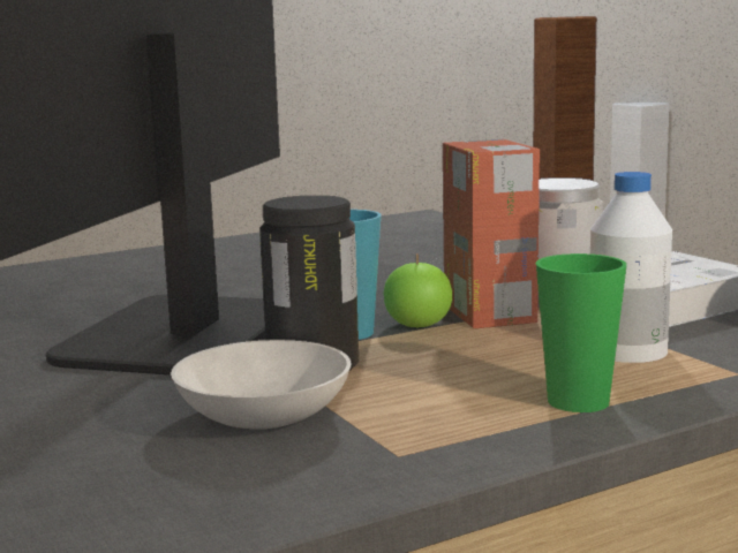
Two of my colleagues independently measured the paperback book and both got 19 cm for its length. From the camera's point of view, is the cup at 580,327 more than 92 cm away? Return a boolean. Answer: false
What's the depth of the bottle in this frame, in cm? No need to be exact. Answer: roughly 88 cm
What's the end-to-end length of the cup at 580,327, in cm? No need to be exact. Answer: roughly 12 cm
